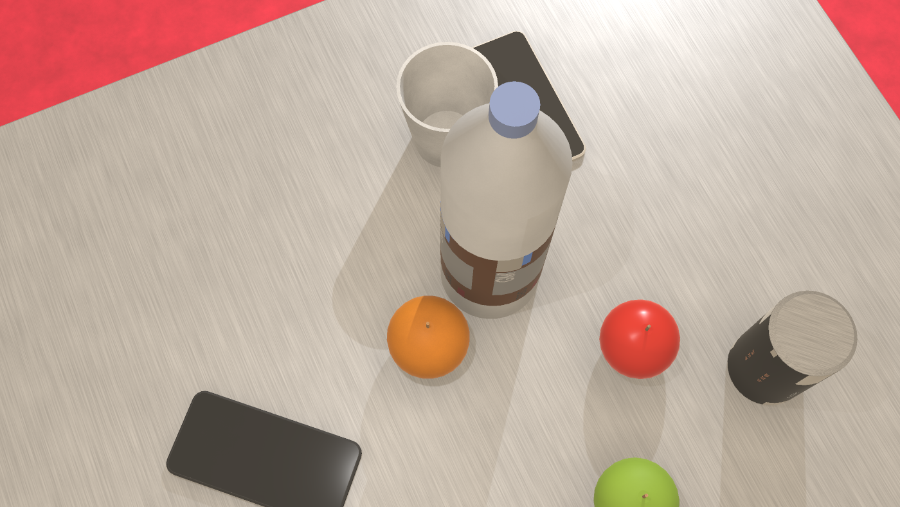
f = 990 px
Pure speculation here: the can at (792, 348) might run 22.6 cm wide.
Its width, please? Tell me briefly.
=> roughly 6.6 cm
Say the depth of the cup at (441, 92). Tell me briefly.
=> Close to 90 cm.
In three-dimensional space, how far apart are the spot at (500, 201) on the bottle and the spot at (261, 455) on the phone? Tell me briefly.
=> Around 32.8 cm.
